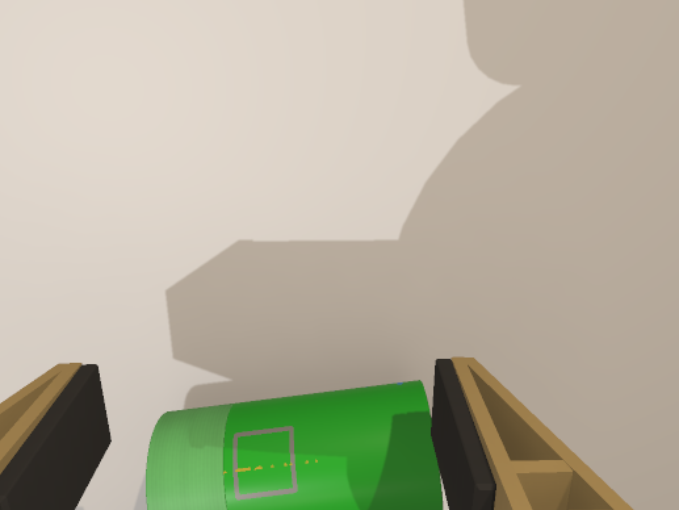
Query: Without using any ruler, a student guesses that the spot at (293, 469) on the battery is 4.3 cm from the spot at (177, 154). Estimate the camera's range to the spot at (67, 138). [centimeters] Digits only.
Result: 10.4
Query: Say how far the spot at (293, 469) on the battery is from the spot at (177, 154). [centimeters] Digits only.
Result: 5.8
